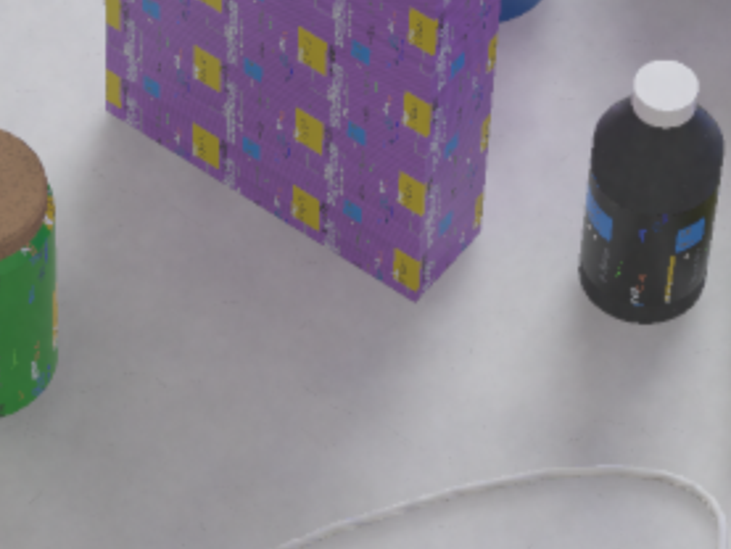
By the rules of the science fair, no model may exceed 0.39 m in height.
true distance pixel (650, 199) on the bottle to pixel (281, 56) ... 0.19 m.
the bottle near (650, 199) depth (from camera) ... 2.5 m.
